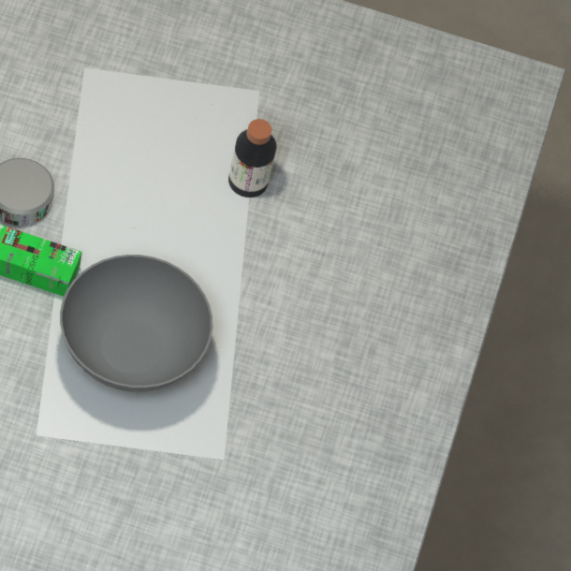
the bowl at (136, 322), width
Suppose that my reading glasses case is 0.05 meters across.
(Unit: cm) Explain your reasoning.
Distance from the camera ~ 373.3 cm
Edges: (60, 323), (212, 323)
Size in pixels = 212 - 60 = 152 px
Focal length ~ 3040 px
True size = distance from the camera * size in pixels / focal length = 373.3 * 152 / 3040 = 18.7 cm
